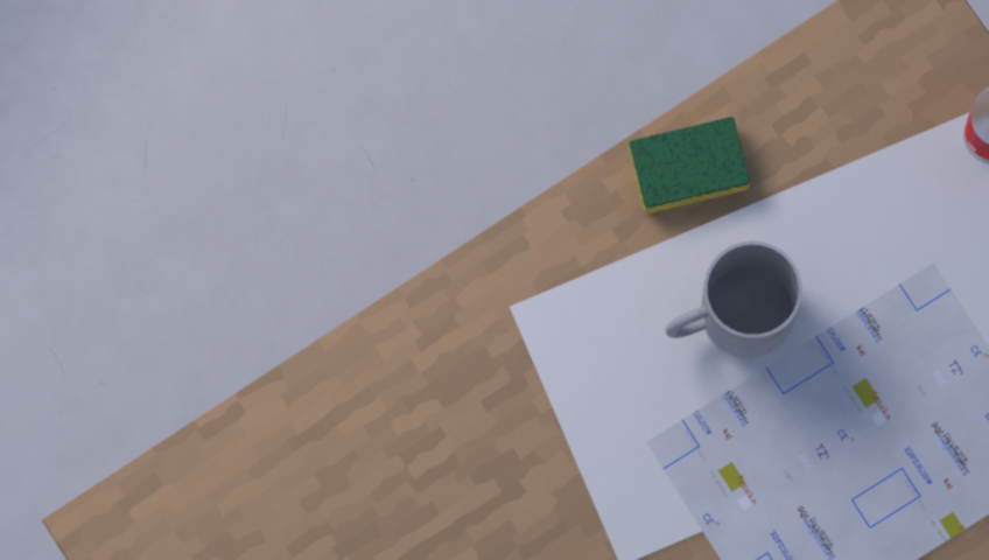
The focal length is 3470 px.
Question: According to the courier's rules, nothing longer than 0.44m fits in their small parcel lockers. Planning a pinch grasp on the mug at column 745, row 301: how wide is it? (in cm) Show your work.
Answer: Distance from the camera ≈ 302.5 cm
Edge pixels: (704, 285), (796, 313)
Apparent span = sqrt((796 - 704)^2 + (313 - 285)^2) = 96 px
Physical span = distance from the camera * apparent span / focal length = 302.5 * 96 / 3470 = 8.4 cm
